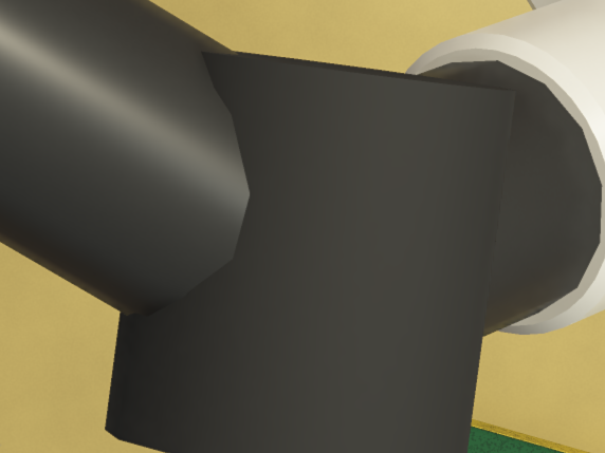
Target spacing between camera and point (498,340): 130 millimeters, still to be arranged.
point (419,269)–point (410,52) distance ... 453 millimeters
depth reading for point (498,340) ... 1437 millimeters
